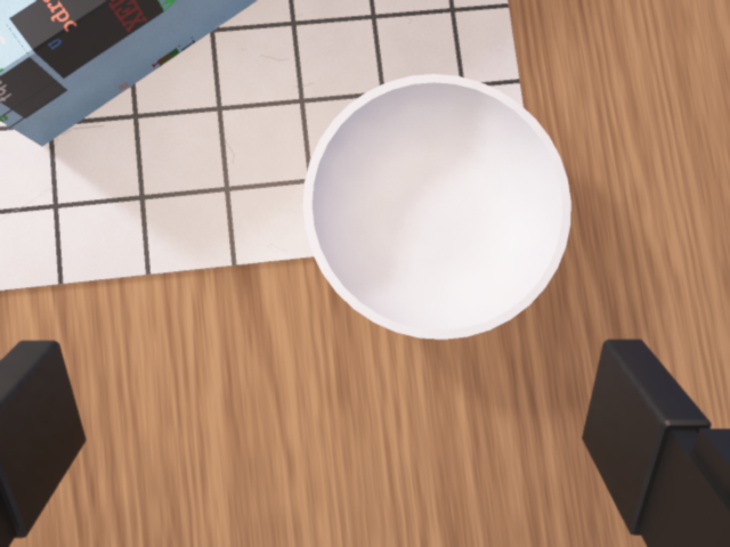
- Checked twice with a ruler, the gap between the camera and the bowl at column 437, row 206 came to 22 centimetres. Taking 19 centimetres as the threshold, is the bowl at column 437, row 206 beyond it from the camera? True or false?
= True
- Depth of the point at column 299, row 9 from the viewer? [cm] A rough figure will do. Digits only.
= 23
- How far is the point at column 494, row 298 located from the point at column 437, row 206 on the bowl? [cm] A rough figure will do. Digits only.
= 4
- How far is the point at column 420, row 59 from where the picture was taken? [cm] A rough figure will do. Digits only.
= 23
